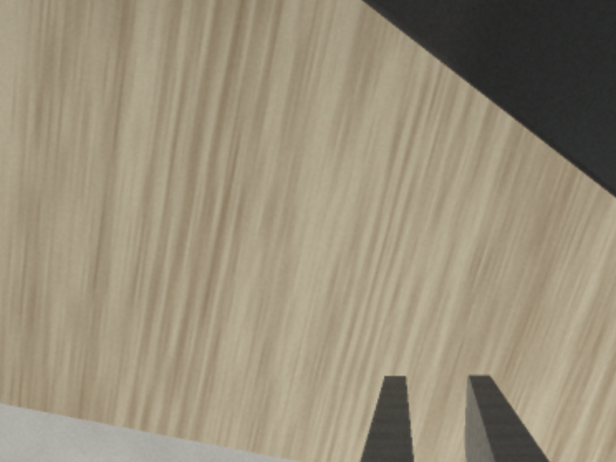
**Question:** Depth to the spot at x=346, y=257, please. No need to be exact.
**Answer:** around 20 cm

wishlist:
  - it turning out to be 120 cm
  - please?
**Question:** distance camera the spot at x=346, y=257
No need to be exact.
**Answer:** around 20 cm

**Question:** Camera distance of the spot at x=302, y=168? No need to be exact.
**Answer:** around 19 cm

